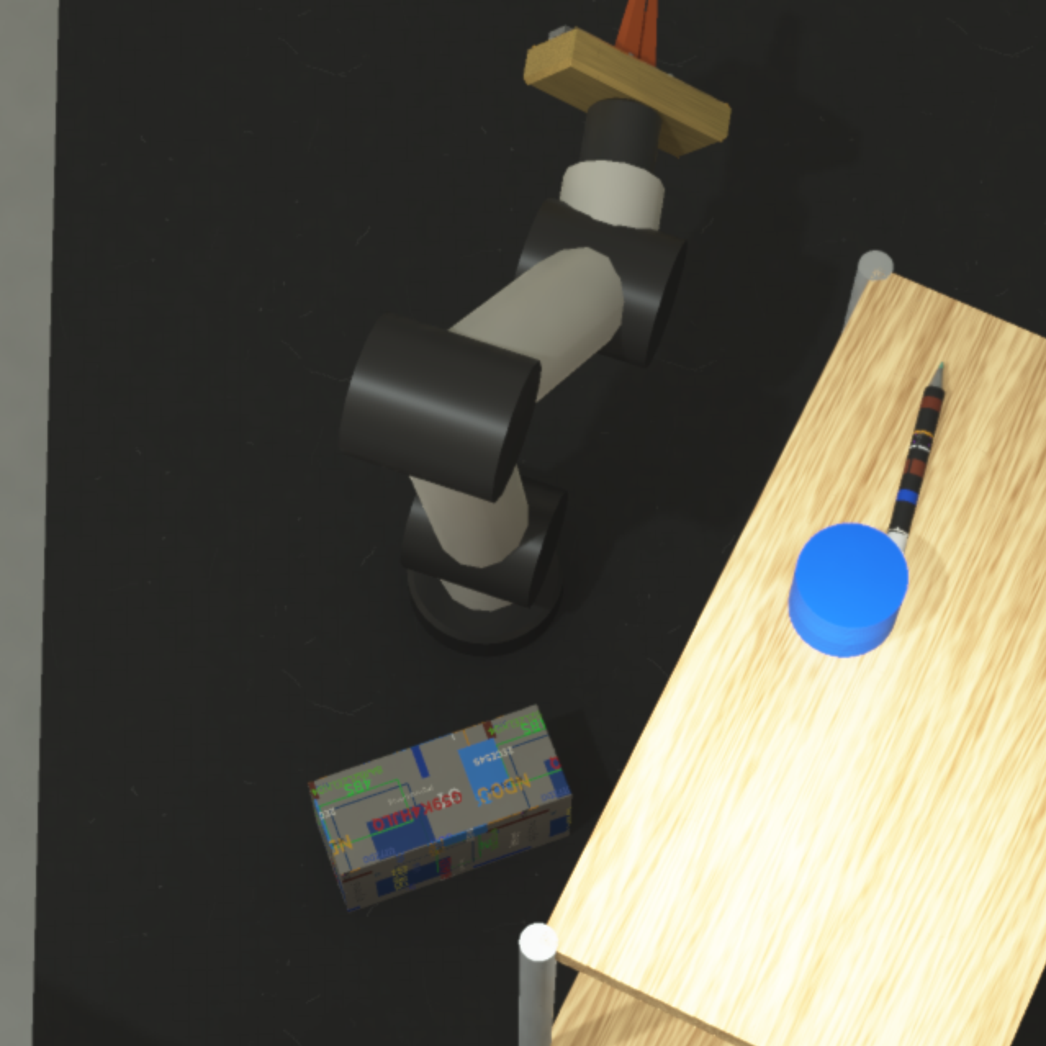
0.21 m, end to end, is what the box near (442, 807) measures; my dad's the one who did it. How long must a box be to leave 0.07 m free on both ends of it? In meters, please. 0.35 m
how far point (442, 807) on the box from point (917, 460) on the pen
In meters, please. ~0.9 m
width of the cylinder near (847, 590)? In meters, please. ~0.06 m
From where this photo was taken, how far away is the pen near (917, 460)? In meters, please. ~1.61 m
